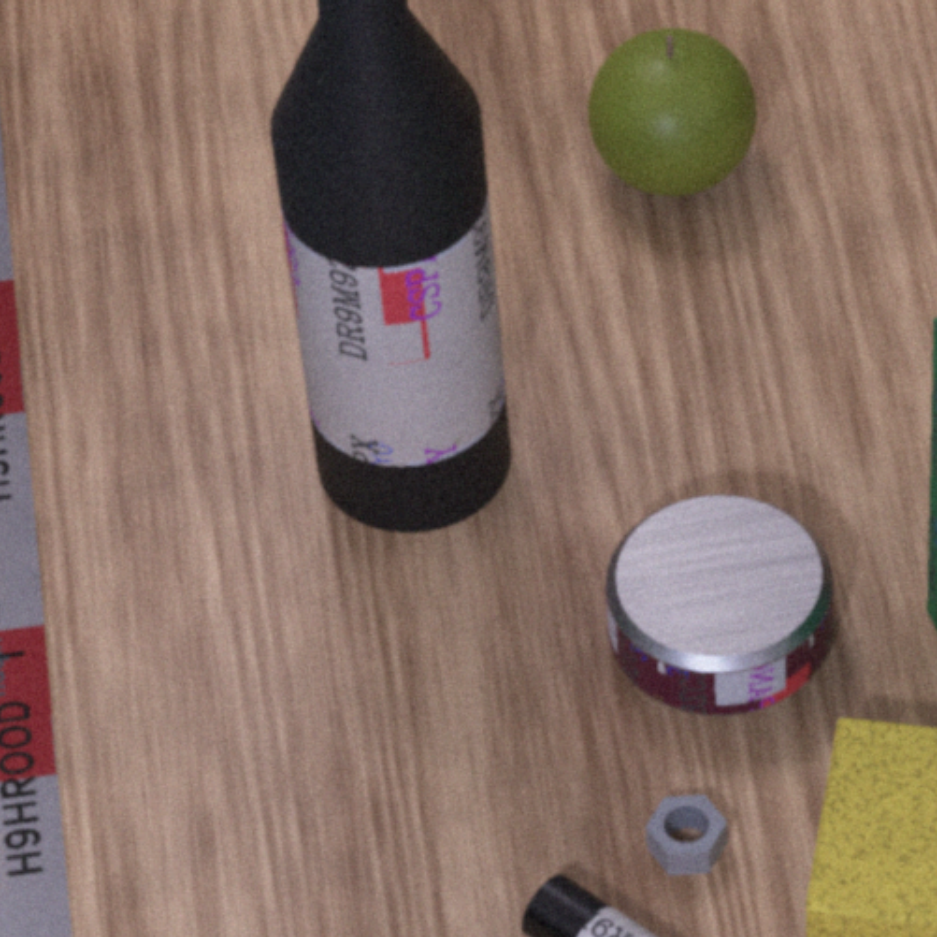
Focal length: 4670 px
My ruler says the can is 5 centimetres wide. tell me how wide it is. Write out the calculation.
Physical size = 5.0 cm (from the question)
No estimate is needed, so the answer is 5.0 cm.
